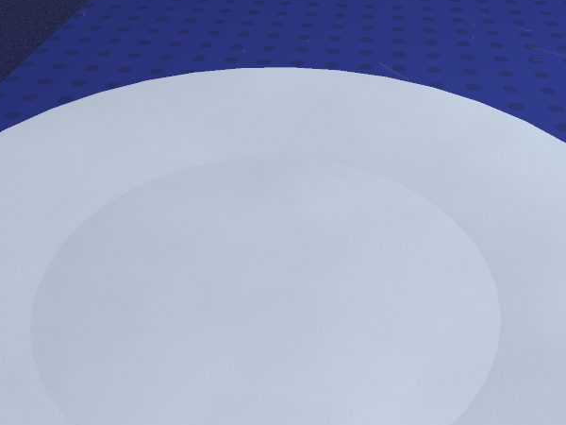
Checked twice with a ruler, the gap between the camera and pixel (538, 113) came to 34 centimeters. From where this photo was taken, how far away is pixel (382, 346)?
21 centimeters.
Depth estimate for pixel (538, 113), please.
34 centimeters.
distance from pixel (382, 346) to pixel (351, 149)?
11.5 centimeters.
